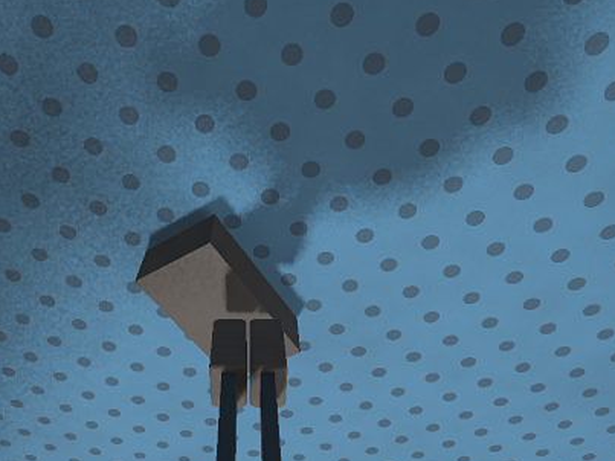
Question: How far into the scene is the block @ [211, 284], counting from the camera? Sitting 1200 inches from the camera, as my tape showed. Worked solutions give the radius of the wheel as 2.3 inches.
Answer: That 1200 inches doesn't fit this picture. I'd estimate 4.9 inches.

